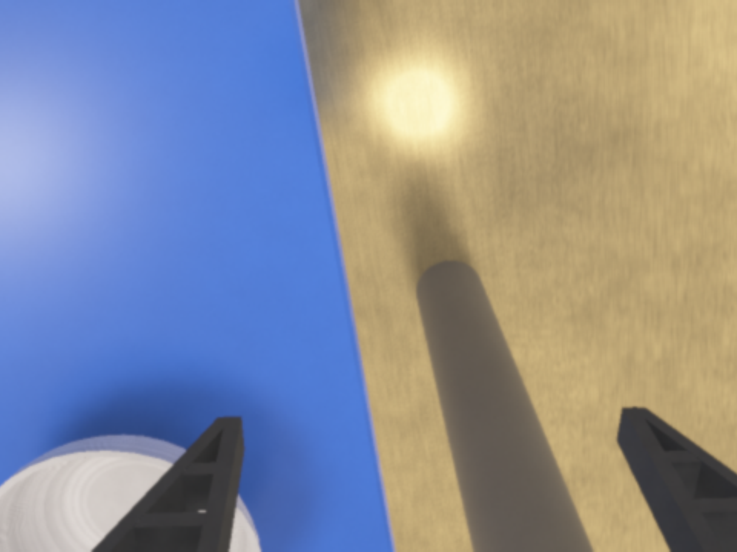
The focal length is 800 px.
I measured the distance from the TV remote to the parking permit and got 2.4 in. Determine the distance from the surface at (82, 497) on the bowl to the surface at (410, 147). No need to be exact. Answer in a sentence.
Measured point to point, the surface at (82, 497) on the bowl and the surface at (410, 147) are 27 in apart.
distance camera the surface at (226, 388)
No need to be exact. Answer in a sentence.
Measured from the camera, the surface at (226, 388) is 14 in away.
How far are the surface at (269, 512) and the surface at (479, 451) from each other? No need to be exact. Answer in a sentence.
Measured in 3D, the distance from the surface at (269, 512) to the surface at (479, 451) is 13 in.
